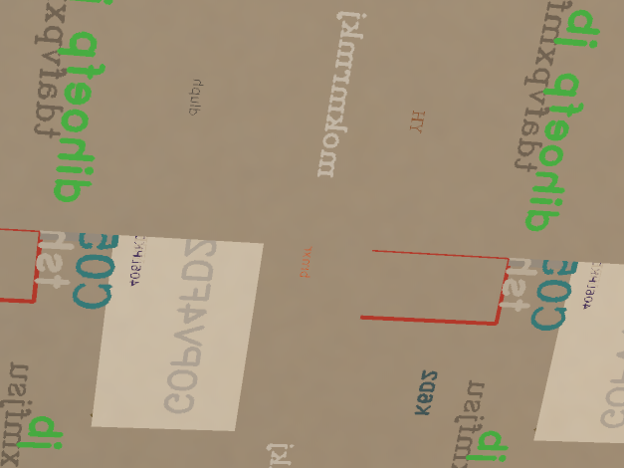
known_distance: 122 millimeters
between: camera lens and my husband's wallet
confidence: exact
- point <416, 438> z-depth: 301 millimeters
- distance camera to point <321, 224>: 282 millimeters
